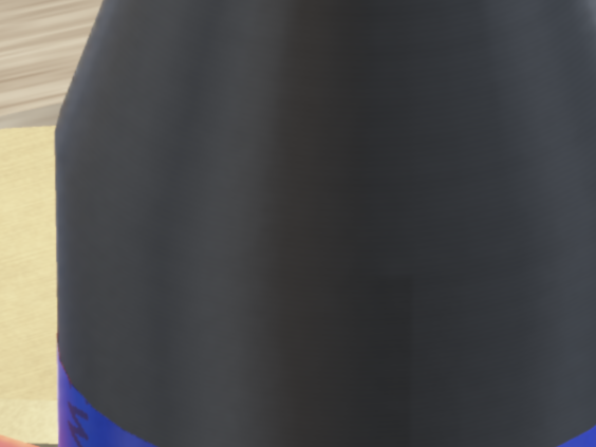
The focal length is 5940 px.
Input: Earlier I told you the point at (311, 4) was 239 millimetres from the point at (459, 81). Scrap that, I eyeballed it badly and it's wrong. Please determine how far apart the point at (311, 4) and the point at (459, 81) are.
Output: 16 millimetres
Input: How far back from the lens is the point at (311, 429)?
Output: 573 millimetres
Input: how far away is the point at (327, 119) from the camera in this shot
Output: 563 millimetres
